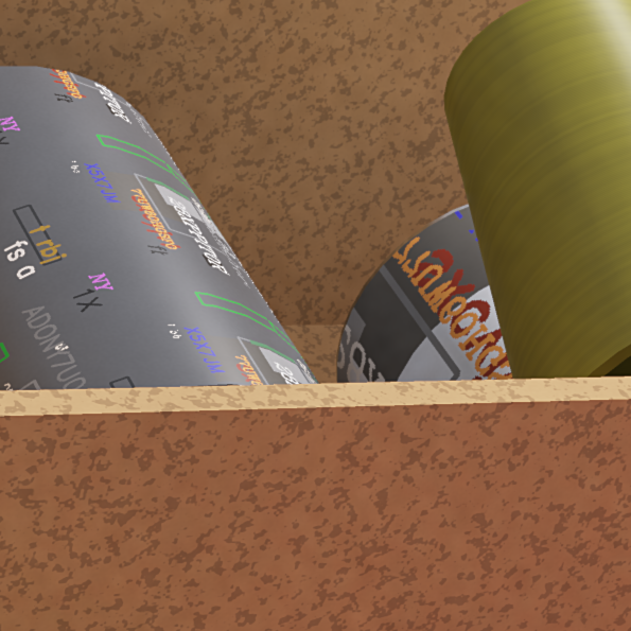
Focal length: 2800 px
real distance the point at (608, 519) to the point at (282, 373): 69 millimeters
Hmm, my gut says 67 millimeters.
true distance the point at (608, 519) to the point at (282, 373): 69 millimeters
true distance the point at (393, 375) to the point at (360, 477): 147 millimeters
